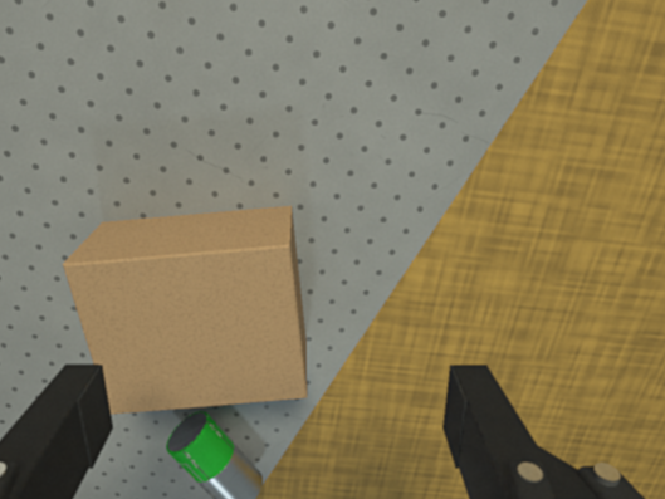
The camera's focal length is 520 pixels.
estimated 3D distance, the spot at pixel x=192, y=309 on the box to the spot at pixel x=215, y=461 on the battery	10.2 cm
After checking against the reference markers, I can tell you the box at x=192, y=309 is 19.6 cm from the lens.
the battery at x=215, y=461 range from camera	25.4 cm
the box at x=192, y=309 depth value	19.6 cm
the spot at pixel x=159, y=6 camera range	19 cm
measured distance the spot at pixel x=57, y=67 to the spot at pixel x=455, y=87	15.5 cm
